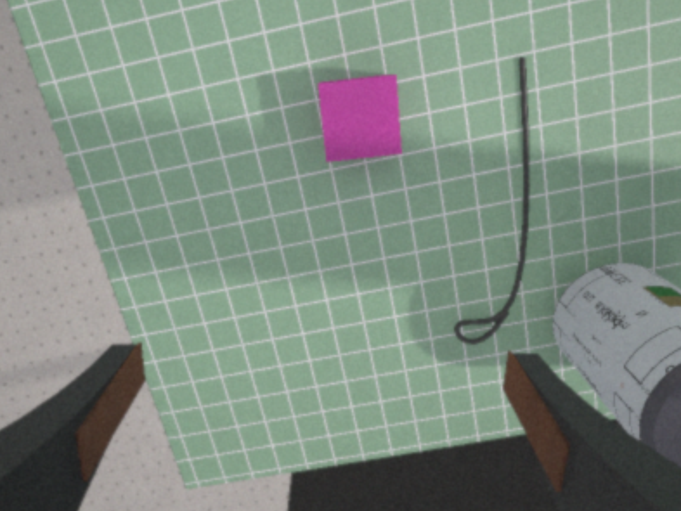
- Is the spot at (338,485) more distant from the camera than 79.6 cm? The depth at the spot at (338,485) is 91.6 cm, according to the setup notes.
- Yes.
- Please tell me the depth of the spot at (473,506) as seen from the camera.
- 82.2 cm.
